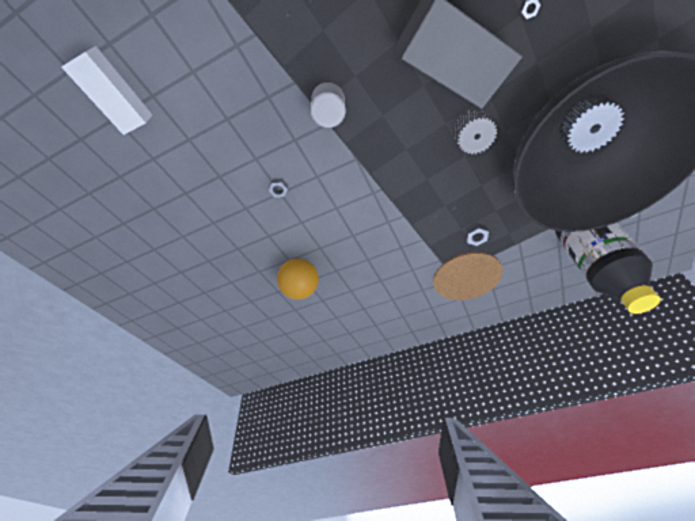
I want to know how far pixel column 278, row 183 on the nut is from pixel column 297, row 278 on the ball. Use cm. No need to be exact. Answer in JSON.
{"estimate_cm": 13}
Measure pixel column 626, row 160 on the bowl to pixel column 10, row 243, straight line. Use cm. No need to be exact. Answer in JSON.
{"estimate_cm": 76}
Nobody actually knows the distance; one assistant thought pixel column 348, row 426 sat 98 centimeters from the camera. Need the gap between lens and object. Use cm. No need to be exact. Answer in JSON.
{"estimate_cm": 68}
